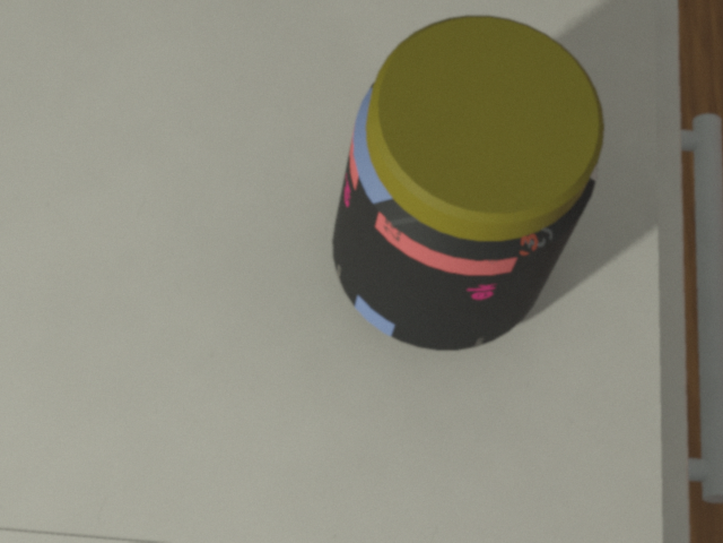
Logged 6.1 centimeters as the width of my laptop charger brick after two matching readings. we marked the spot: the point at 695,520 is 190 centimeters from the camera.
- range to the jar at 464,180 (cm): 50.4
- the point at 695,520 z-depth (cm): 190
